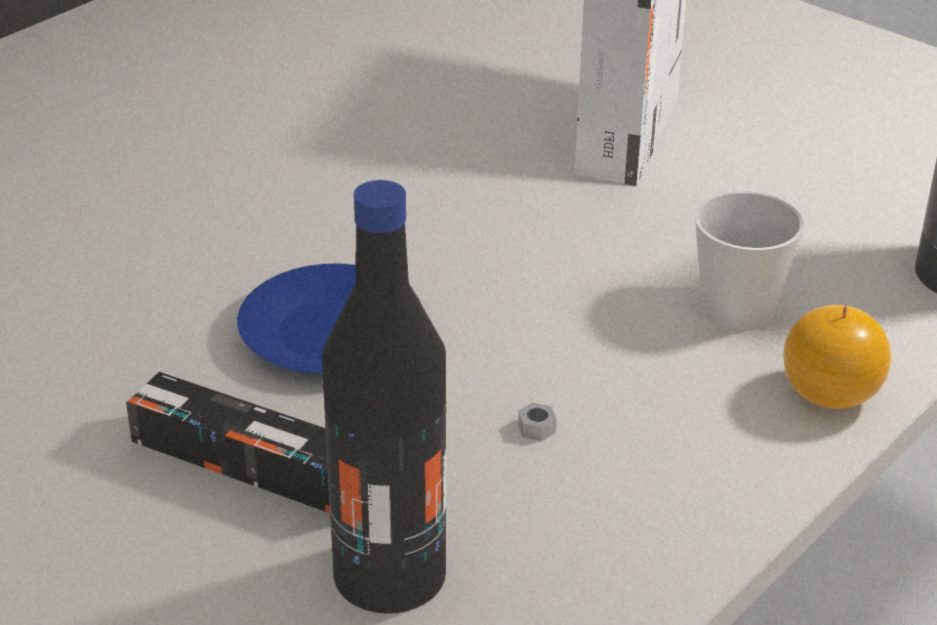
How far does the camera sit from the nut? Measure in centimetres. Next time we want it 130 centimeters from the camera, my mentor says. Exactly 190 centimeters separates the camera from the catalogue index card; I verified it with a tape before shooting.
126.2

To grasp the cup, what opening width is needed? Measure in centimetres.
7.5

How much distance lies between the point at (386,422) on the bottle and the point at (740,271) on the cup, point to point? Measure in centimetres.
41.7

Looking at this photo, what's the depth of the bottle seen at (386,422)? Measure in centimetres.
100.6

